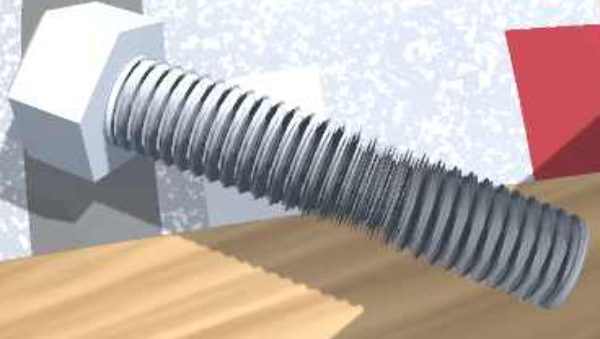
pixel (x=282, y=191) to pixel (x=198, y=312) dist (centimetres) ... 3.7
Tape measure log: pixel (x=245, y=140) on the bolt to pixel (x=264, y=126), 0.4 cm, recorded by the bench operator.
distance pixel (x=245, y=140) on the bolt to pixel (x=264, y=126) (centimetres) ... 0.4
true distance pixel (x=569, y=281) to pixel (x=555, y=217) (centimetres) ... 1.1
